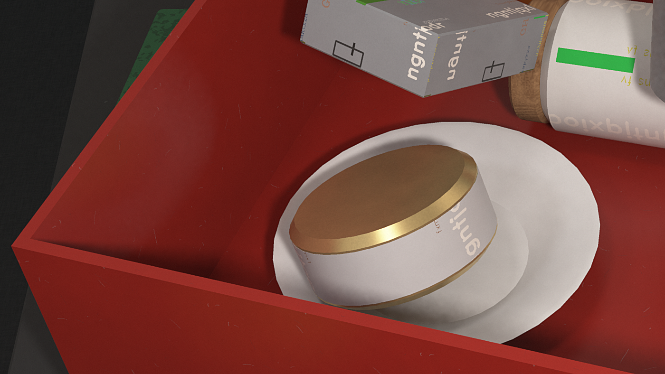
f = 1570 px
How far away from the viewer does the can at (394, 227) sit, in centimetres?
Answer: approximately 63 cm
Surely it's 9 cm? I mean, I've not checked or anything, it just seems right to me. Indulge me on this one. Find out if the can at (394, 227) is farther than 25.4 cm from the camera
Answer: yes
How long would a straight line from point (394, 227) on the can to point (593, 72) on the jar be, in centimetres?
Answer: approximately 13.1 cm
